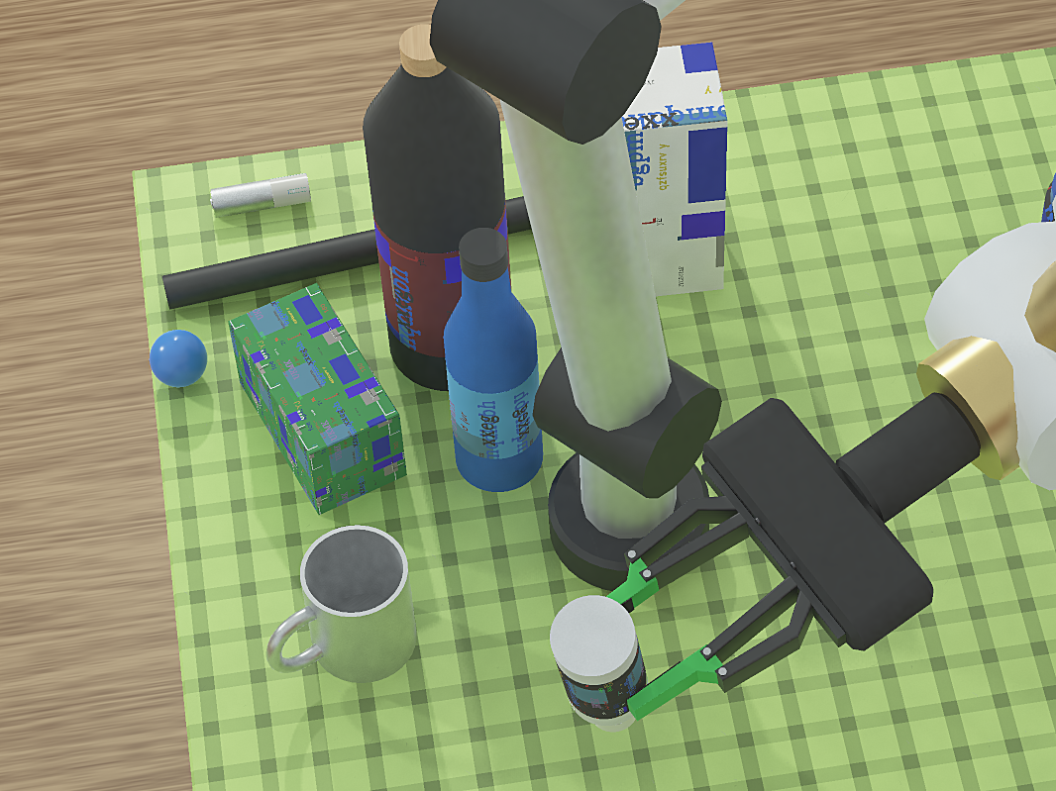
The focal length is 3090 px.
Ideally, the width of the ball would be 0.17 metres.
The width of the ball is 0.04 metres.
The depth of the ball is 2.11 metres.
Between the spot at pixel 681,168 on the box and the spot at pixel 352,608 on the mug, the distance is 0.37 metres.
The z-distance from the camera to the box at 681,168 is 2.07 metres.
